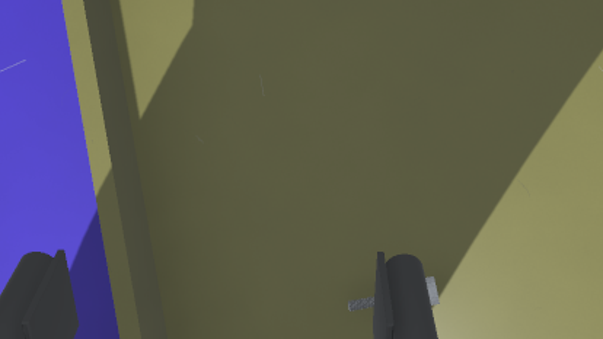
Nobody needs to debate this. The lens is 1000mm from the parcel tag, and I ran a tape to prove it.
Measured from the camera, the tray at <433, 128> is 253mm away.
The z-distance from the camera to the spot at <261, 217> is 262mm.
